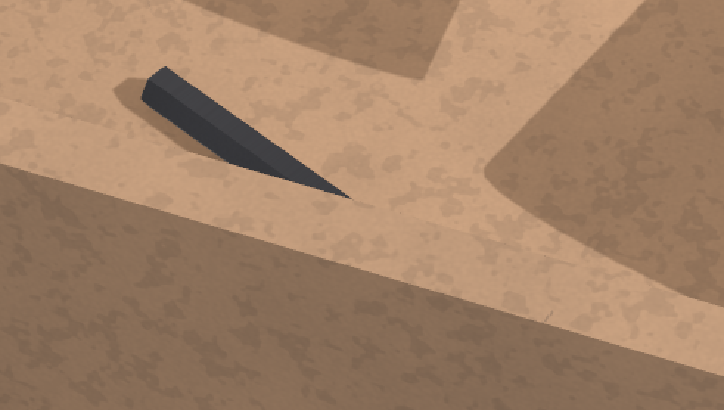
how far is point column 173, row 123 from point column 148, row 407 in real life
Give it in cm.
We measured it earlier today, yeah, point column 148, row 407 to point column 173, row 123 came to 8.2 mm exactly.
Roughly 8.2cm. The 8.2 mm figure must have the wrong number or unit.
